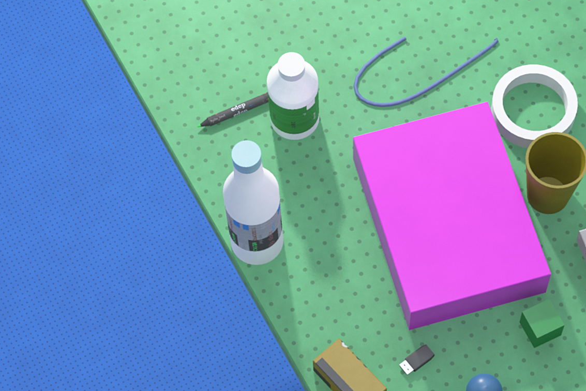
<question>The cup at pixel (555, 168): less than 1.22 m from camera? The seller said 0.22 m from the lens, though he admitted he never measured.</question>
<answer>No.</answer>
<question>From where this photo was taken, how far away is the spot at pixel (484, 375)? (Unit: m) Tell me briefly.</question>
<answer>The spot at pixel (484, 375) is at a depth of 1.87 m.</answer>
